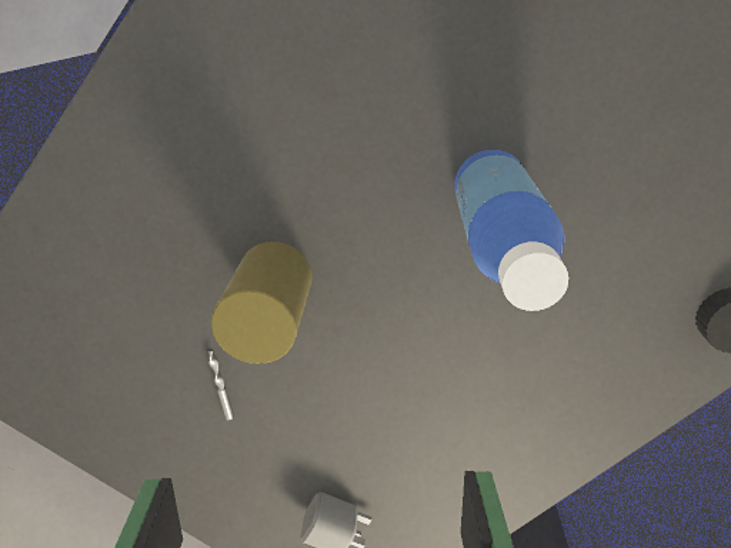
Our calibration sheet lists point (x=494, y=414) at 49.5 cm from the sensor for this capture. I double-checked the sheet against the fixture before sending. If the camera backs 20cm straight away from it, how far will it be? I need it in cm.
69.5
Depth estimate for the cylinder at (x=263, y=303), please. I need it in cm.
36.8
